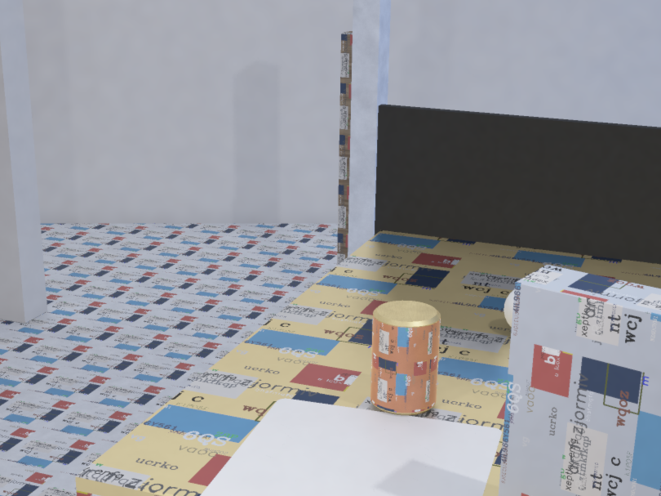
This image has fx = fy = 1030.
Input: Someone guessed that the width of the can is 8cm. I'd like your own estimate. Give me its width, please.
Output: 7.2cm
